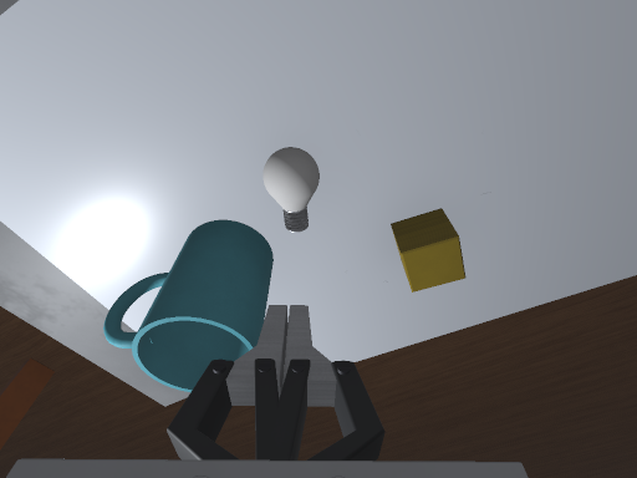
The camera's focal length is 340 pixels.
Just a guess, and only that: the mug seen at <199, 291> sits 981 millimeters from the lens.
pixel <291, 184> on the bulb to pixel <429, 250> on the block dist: 103 millimeters
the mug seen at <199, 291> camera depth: 196 millimeters
